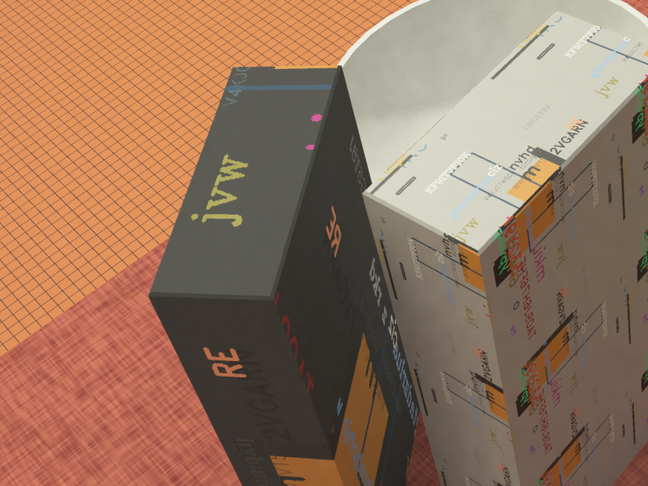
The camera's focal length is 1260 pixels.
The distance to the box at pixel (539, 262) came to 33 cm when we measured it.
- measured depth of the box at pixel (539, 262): 33 cm
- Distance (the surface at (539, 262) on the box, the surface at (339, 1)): 150 cm
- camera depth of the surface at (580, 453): 41 cm
